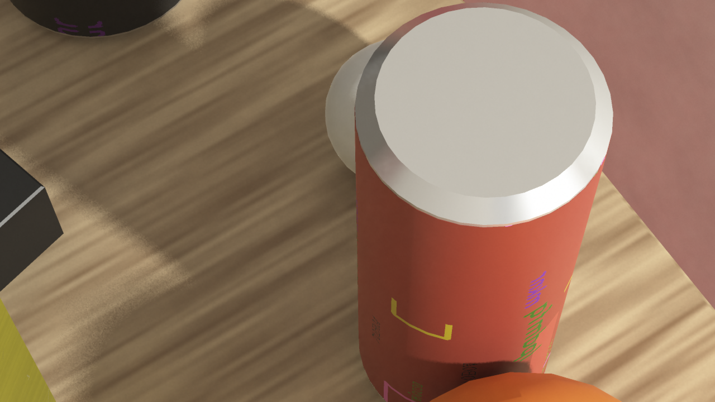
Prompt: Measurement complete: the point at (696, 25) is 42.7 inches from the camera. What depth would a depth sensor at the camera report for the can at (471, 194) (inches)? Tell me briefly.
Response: Depth: 14.8 inches.

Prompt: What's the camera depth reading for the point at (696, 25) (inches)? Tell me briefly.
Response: Depth: 42.7 inches.

